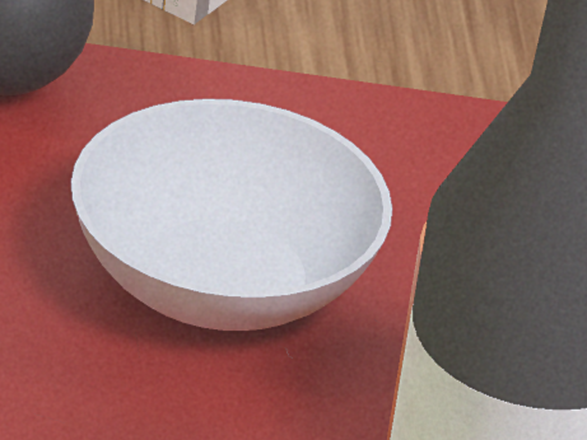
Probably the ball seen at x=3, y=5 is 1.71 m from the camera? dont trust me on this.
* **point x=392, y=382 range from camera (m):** 1.41
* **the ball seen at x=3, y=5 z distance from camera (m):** 1.47
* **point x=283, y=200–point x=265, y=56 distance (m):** 0.11
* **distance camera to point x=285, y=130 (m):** 1.47
